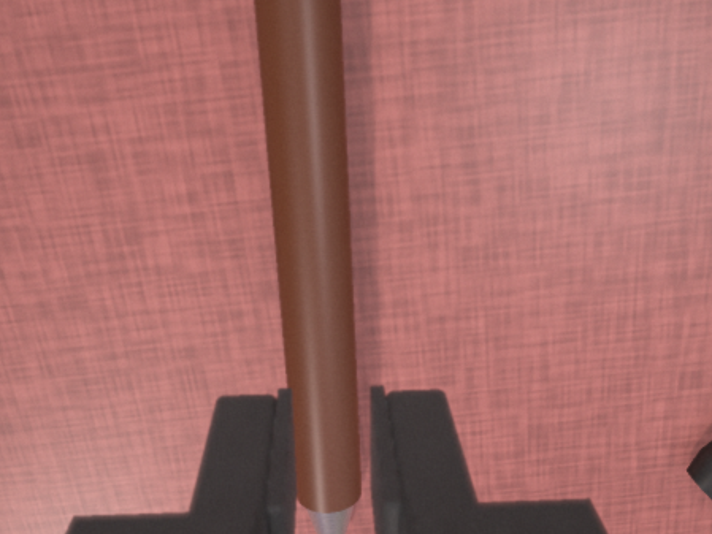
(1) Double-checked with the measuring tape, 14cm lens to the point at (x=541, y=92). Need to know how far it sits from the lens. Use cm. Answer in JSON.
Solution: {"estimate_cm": 14}
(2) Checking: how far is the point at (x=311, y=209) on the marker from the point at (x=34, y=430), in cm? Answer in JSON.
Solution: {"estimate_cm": 8}
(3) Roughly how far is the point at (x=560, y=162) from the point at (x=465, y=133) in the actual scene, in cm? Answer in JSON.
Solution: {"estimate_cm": 2}
